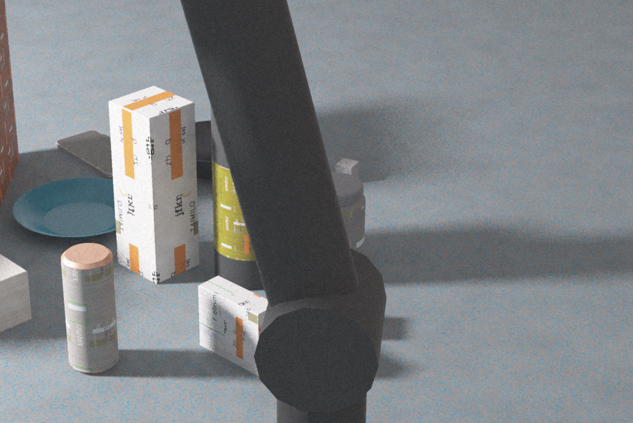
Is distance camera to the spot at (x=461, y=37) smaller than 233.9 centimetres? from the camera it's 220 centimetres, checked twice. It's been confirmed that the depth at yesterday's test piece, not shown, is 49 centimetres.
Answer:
Yes.
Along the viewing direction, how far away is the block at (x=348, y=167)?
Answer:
172.7 centimetres.
